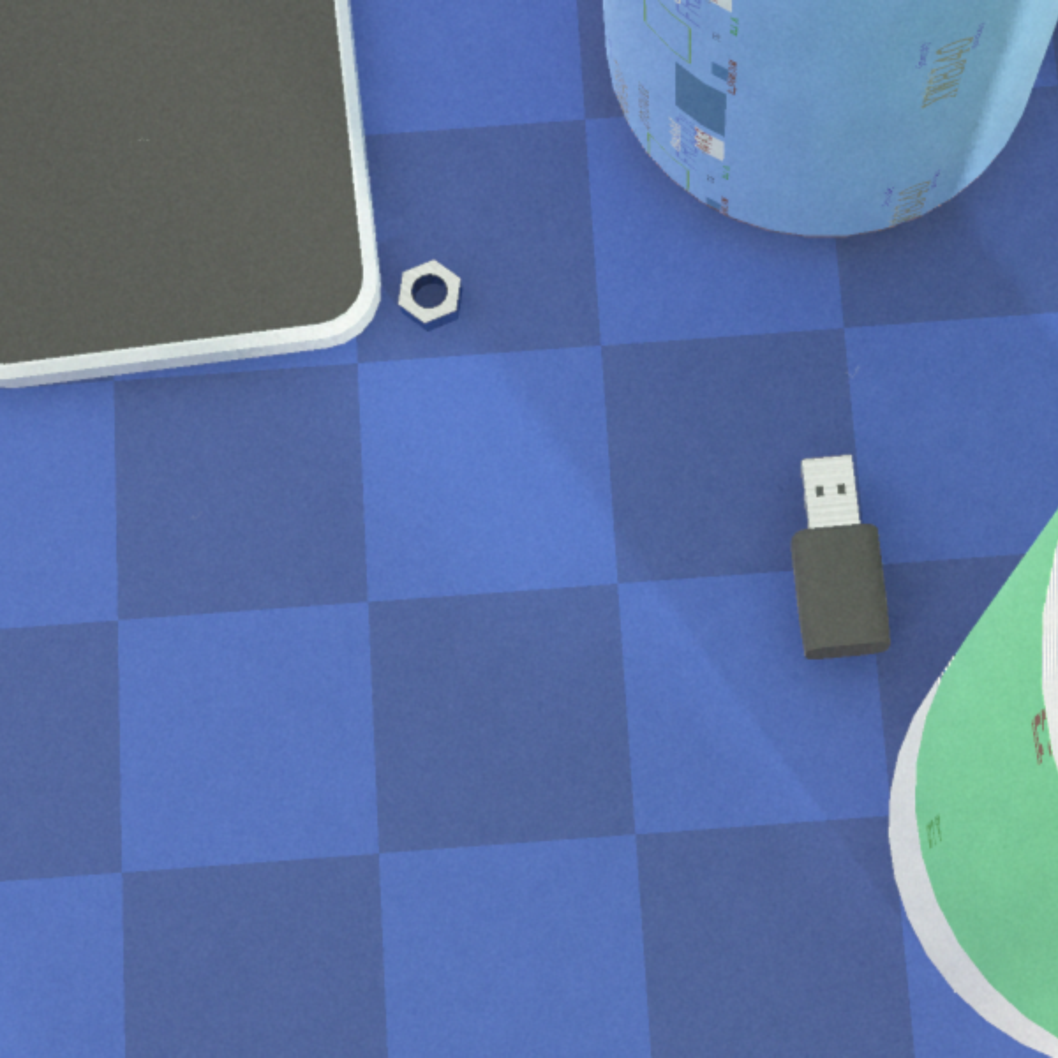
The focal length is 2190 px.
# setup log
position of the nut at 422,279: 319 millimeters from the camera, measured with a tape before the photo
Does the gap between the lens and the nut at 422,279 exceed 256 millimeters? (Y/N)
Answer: Y
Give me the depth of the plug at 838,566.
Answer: about 301 millimeters
